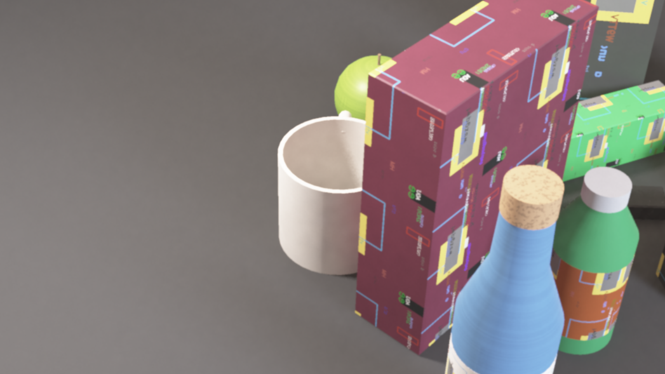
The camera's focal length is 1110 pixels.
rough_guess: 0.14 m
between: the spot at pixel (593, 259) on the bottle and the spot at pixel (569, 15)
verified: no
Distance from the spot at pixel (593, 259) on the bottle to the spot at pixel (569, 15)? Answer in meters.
0.157 m
